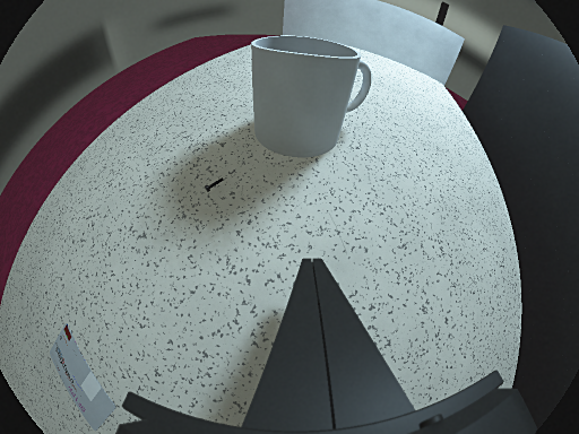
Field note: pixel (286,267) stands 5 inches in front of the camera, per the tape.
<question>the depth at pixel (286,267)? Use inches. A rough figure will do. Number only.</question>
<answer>5</answer>
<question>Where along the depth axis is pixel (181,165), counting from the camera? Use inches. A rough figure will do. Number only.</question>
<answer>7</answer>
